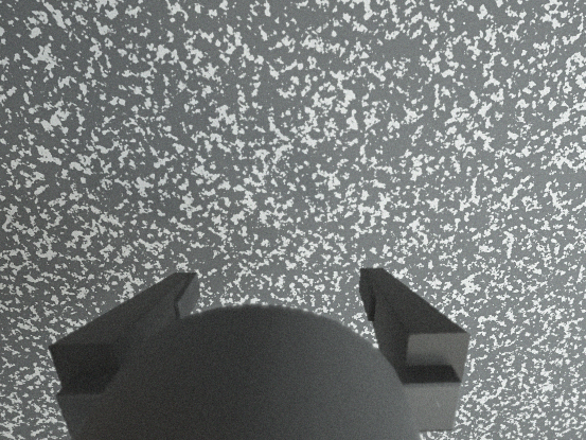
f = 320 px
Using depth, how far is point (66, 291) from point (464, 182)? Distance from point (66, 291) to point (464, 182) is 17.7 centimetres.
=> 17.7 centimetres.
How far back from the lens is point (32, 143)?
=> 12.3 centimetres.
